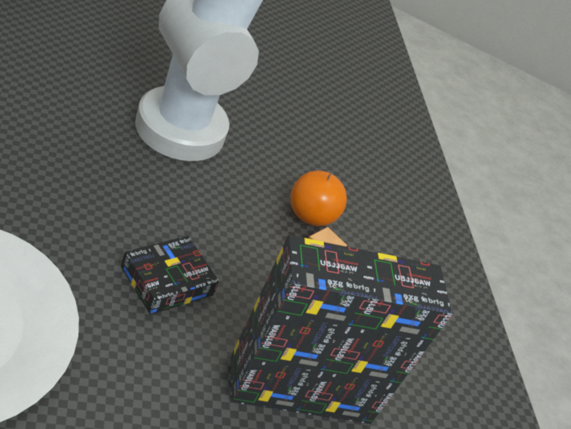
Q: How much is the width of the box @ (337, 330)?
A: 17.6 centimetres.
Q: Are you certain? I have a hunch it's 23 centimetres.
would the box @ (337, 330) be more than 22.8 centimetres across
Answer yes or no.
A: No.
